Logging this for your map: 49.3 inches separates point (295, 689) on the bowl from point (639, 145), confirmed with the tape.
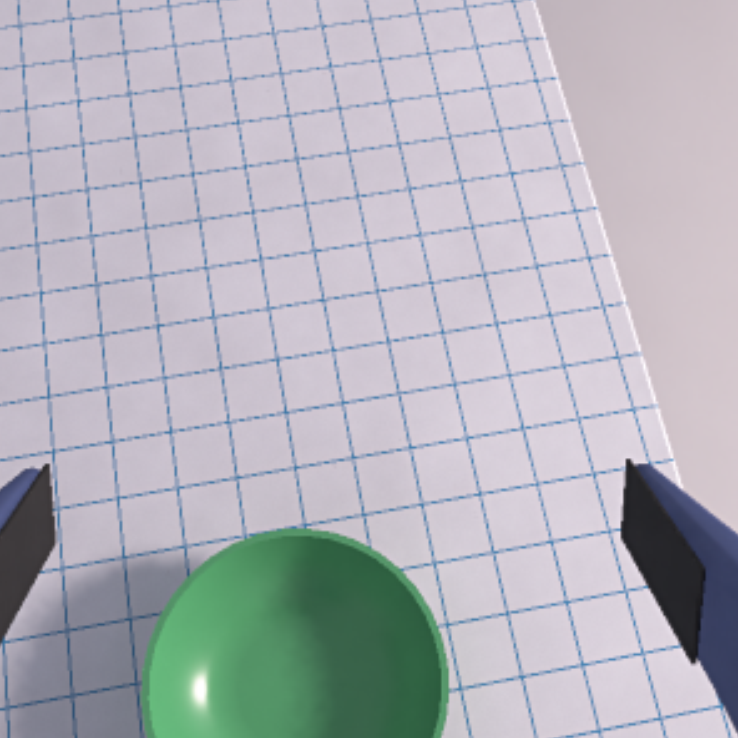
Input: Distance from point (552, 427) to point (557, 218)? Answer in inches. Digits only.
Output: 4.3
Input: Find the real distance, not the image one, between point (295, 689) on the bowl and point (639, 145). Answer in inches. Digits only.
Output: 49.3
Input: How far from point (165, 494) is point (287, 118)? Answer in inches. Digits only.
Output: 8.1
